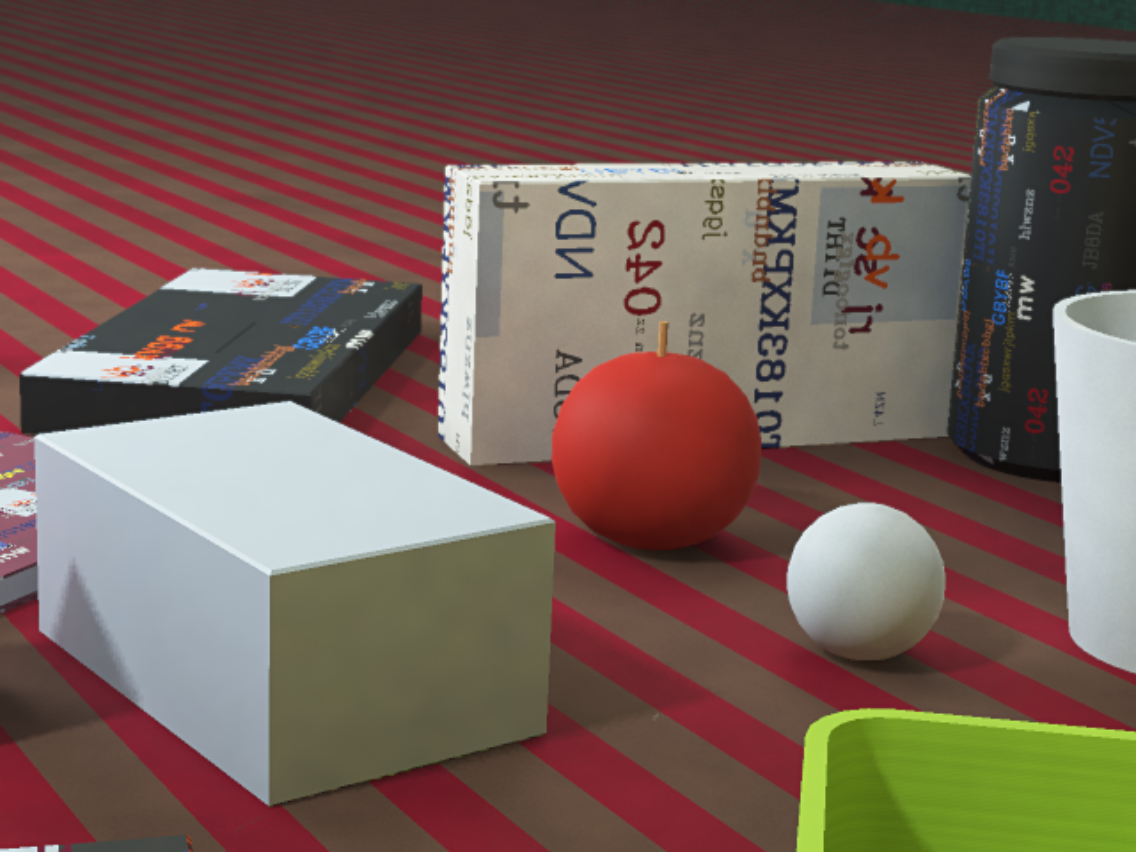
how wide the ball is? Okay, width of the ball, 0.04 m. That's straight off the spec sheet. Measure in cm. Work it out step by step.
Actual size ≈ 4.0 cm, as given
No estimate is needed, so the answer is 4.0 cm.
